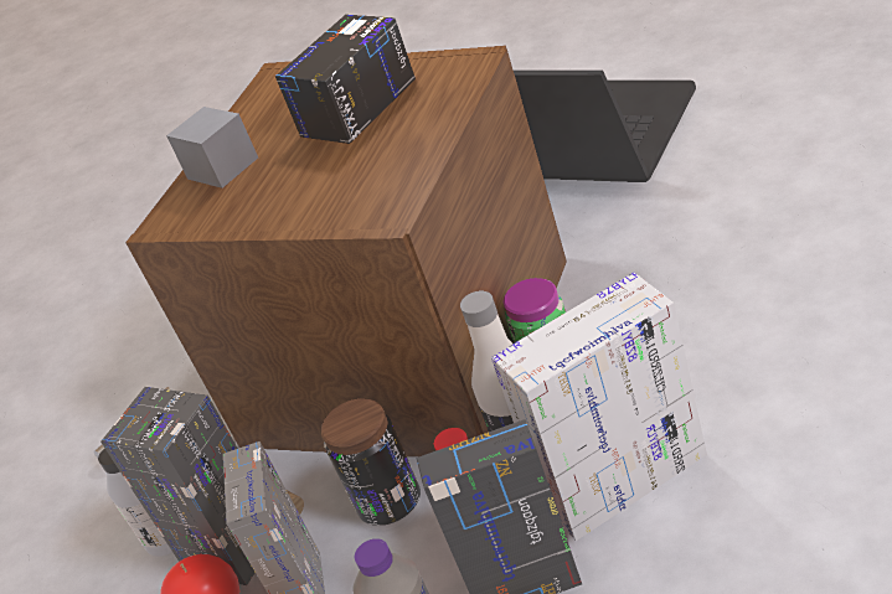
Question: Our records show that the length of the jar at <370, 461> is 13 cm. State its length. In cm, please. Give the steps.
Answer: Physical size = 13.0 cm (from the question)
No estimate is needed, so the answer is 13.0 cm.
